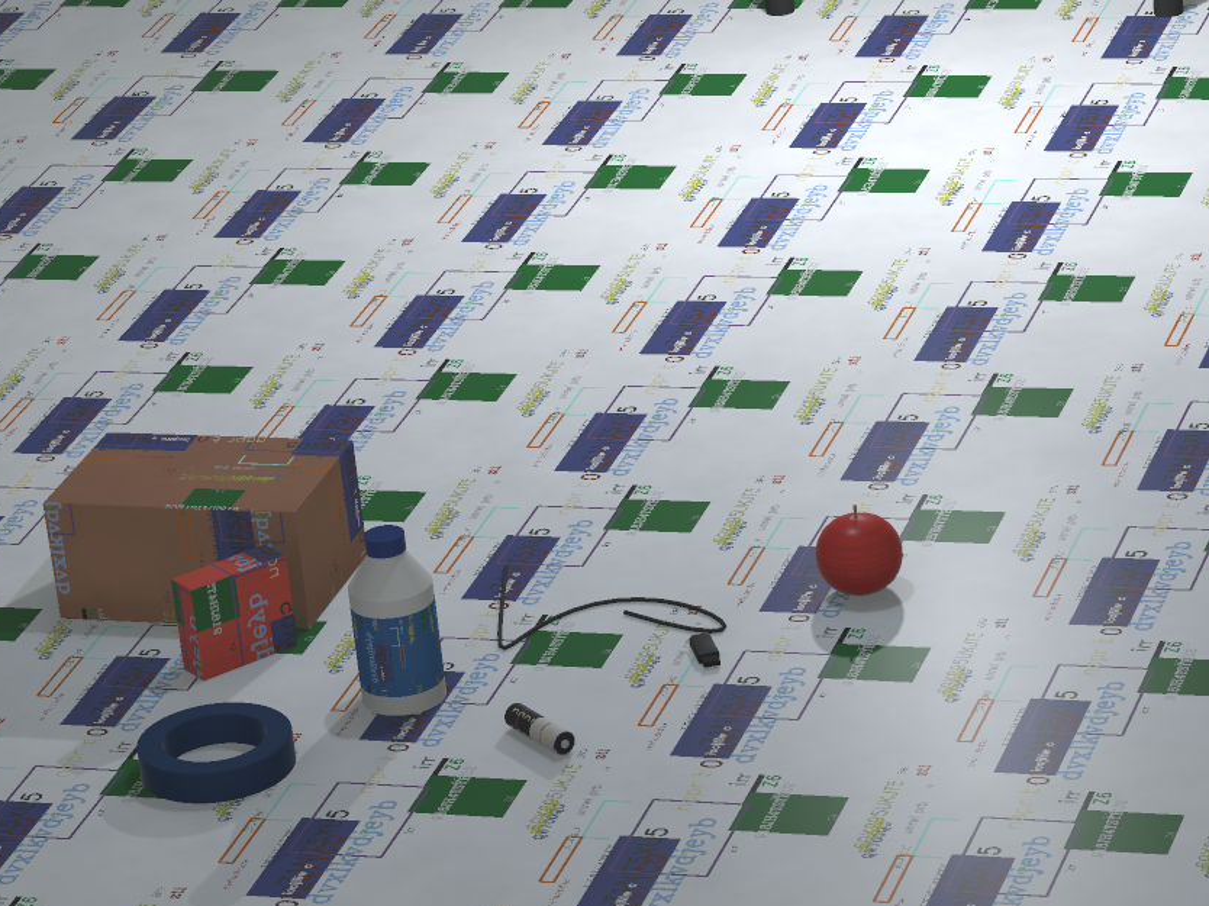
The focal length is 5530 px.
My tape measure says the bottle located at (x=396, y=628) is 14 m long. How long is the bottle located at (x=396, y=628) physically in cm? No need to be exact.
Roughly 14 cm. The 14 m figure must have the wrong number or unit.
